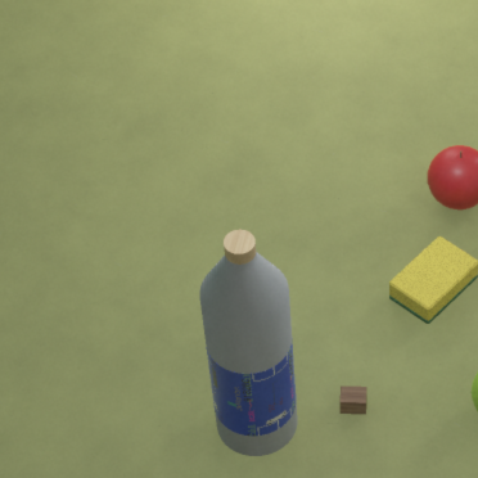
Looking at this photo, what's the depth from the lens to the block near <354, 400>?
1.91 meters

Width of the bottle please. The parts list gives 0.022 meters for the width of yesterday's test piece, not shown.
0.09 meters

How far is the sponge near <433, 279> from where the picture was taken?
2 meters

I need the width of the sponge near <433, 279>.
0.07 meters

